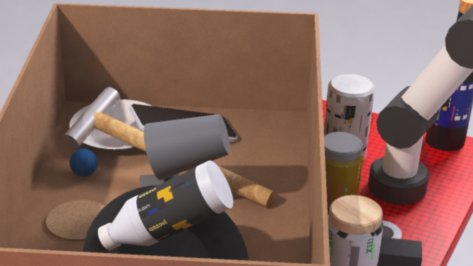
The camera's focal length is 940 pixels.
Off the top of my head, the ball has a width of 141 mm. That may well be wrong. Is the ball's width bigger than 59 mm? no
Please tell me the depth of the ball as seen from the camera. roughly 1328 mm
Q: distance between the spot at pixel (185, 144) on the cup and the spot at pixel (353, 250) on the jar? roughly 266 mm
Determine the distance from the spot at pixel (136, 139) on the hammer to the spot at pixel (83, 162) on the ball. roughly 82 mm
